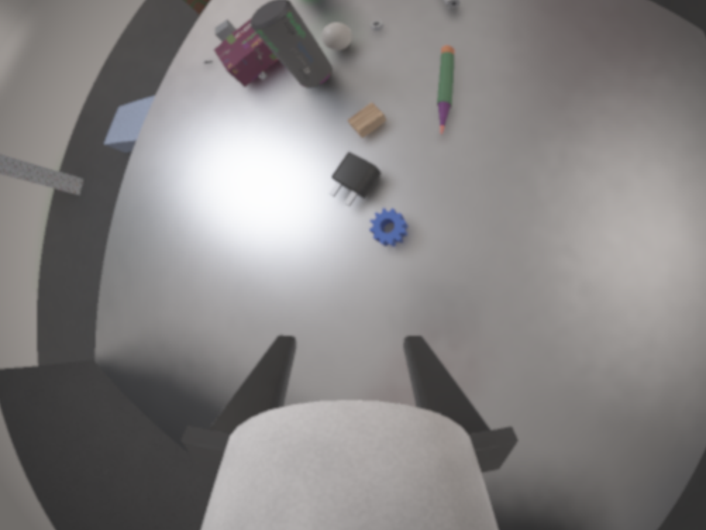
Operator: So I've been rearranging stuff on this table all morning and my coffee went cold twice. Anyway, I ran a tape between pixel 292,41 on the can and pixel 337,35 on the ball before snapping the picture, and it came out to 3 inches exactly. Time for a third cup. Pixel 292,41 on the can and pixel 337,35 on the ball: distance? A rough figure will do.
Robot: 3 inches
